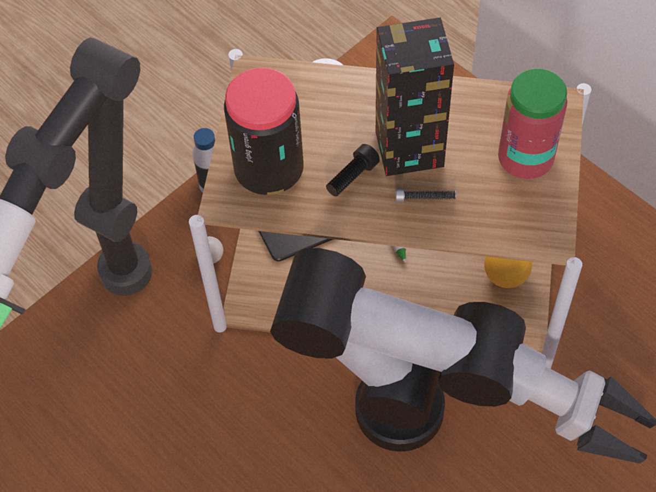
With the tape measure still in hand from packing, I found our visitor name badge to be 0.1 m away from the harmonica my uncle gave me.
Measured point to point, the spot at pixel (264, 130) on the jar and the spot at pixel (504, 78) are 1.07 m apart.
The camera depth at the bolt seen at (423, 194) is 1.49 m.
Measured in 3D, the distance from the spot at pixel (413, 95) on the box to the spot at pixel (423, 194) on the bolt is 0.15 m.
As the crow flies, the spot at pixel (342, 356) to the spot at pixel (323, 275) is 0.12 m.
